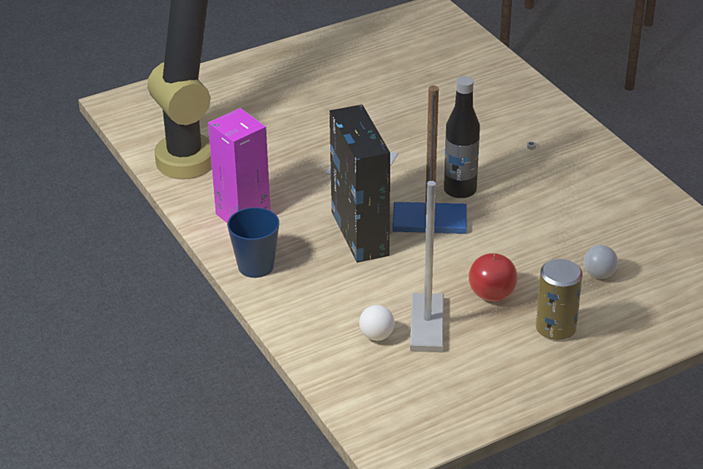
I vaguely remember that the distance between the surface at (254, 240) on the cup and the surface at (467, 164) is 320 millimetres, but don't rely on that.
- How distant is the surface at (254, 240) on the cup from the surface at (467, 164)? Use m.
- Somewhere around 0.43 metres.
